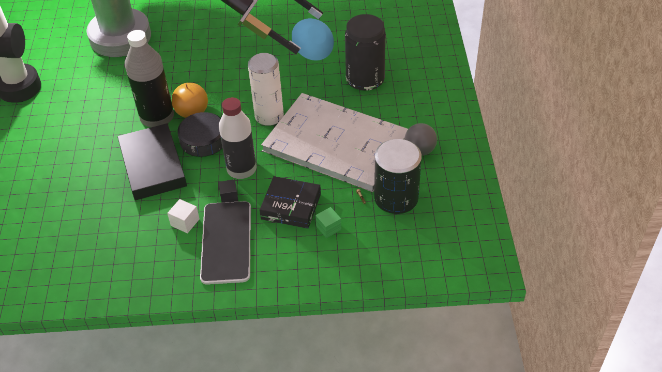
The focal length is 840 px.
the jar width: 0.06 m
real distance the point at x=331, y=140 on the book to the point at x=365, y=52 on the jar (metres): 0.15
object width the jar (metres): 0.06
